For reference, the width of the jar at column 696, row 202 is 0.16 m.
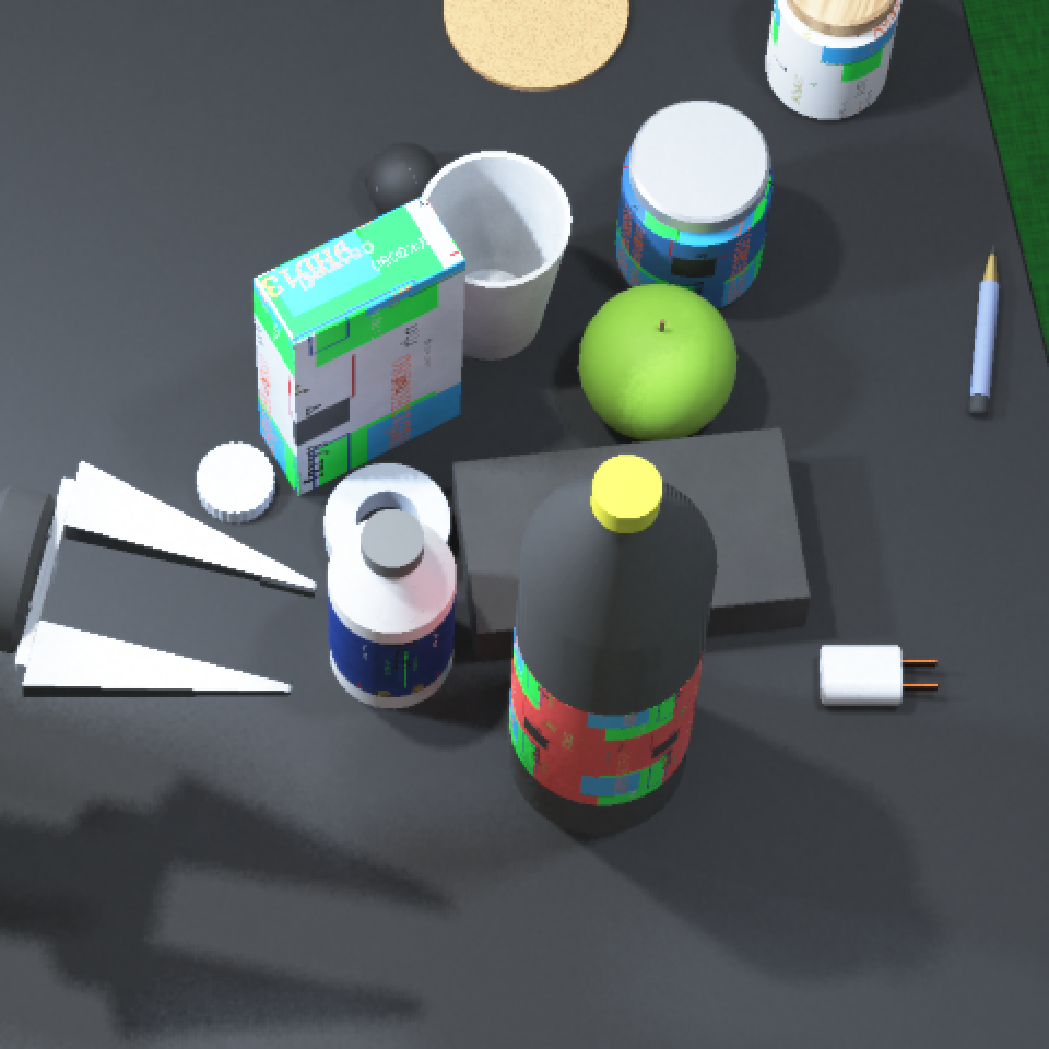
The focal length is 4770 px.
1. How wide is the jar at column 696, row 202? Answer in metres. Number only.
0.16
